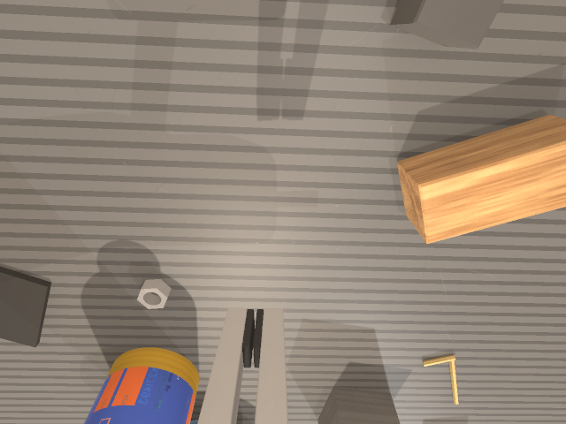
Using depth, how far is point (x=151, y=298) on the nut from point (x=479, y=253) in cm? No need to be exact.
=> In the real scene, point (x=151, y=298) on the nut and point (x=479, y=253) are separated by 20 cm, point to point.
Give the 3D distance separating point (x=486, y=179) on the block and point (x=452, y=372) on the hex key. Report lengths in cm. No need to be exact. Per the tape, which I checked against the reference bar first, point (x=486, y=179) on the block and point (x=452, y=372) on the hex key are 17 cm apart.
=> A string stretched from point (x=486, y=179) on the block to point (x=452, y=372) on the hex key would measure 17 cm.
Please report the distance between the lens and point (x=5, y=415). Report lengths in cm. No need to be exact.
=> Point (x=5, y=415) is at a depth of 26 cm.
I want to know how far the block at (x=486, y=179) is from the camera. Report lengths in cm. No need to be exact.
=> The range from the camera to the block at (x=486, y=179) is 13 cm.
